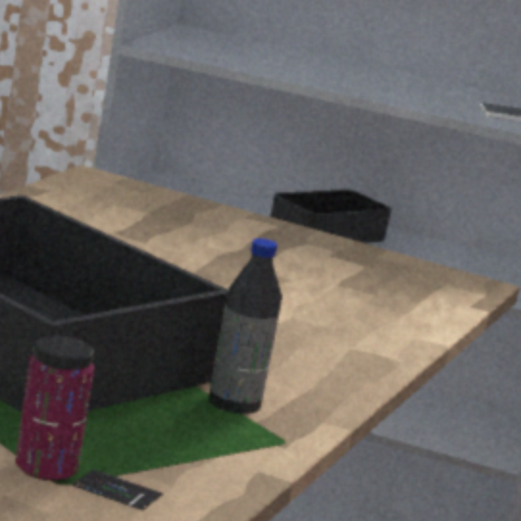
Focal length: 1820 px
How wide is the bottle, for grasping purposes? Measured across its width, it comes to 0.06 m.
0.06 m.
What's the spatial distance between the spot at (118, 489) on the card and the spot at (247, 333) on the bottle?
0.31 m.
